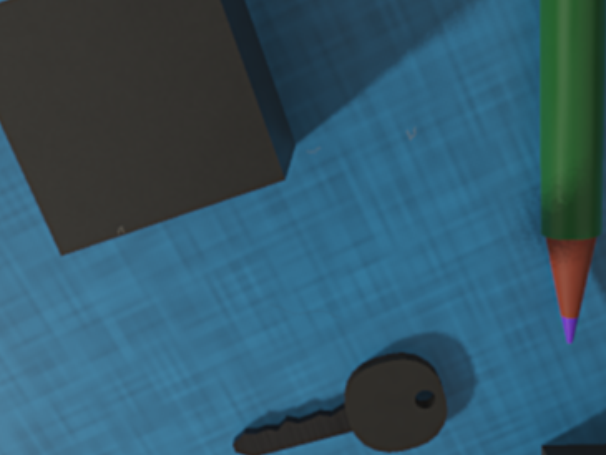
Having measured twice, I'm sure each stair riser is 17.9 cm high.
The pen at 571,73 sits 12.6 cm from the camera.
